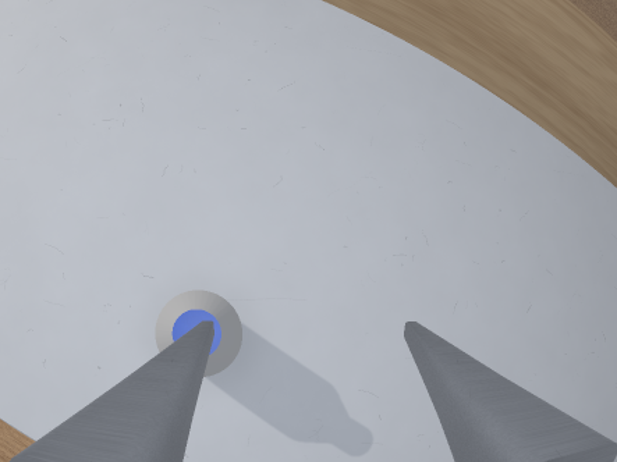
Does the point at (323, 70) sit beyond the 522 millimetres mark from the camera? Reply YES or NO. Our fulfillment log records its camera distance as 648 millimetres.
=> YES
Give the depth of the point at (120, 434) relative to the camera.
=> about 88 millimetres
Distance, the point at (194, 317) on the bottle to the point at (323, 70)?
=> about 489 millimetres
